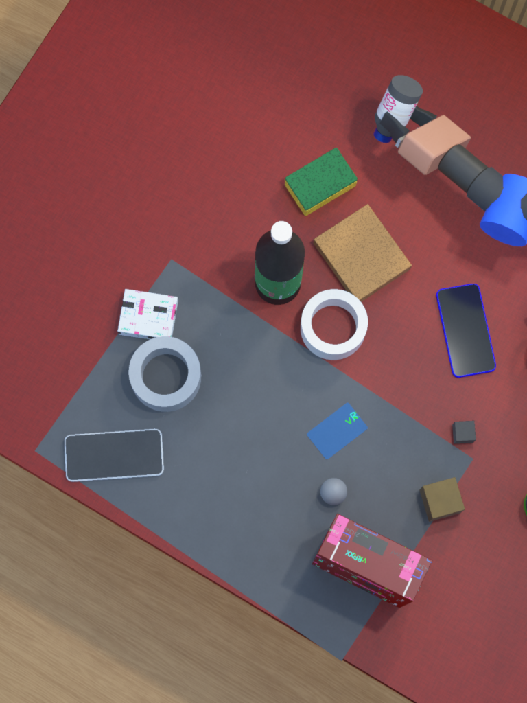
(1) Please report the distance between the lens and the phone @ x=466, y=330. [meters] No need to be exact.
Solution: 2.5 m
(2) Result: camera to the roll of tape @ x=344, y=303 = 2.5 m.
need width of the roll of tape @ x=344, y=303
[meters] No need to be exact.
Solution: 0.1 m
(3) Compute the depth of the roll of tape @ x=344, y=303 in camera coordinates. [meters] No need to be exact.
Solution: 2.5 m
